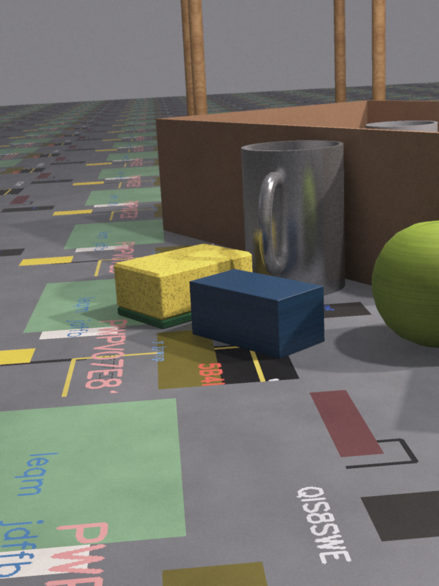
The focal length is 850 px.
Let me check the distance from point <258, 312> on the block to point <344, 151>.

Looks like 20.4cm.

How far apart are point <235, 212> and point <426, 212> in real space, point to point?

Close to 24.5cm.

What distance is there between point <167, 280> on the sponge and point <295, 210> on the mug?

It's about 11.5cm.

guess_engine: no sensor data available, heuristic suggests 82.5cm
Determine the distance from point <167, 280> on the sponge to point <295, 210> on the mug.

~11.5cm

